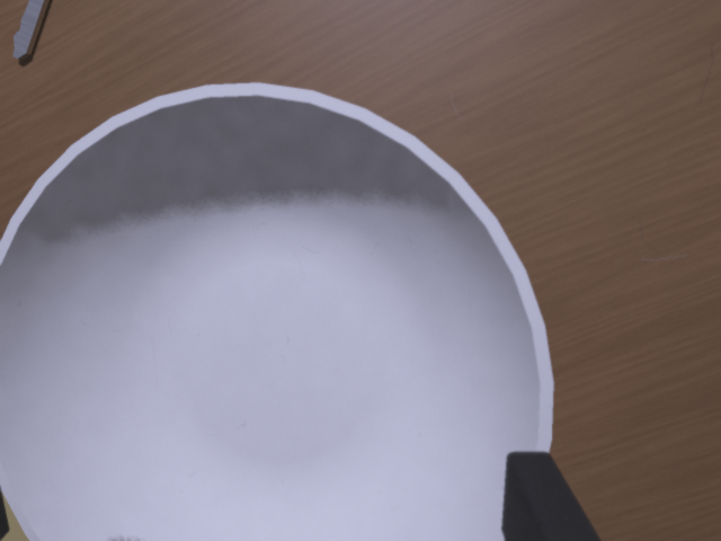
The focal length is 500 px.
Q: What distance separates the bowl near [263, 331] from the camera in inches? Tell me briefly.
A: Somewhere near 6.4 inches.
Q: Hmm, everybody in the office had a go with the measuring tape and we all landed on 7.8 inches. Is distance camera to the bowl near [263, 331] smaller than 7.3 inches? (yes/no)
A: no
